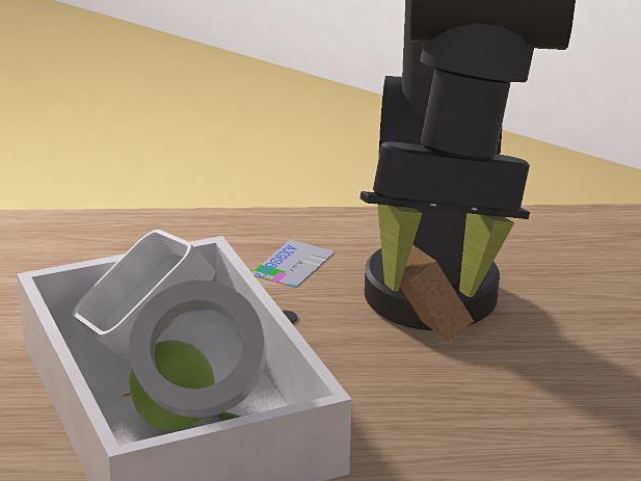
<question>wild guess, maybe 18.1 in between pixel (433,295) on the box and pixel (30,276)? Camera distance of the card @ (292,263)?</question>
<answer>Approx. 58.1 in</answer>
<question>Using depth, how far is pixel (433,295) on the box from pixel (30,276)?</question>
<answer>Approx. 17.1 in</answer>
